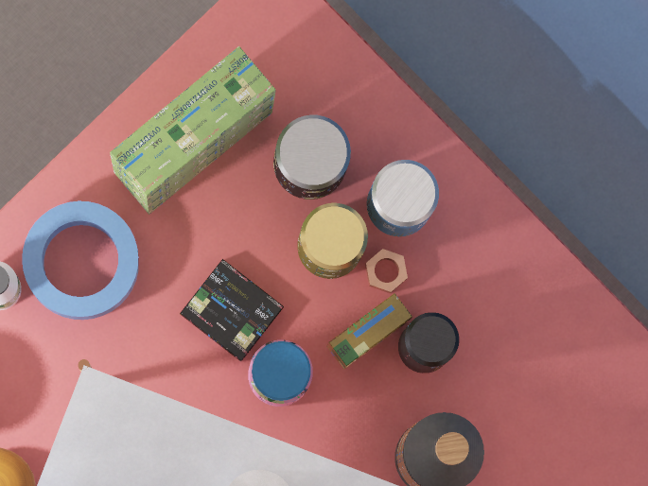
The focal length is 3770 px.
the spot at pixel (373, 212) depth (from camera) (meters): 3.74
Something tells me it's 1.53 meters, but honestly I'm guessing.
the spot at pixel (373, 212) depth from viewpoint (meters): 3.74
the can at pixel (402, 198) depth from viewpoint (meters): 3.69
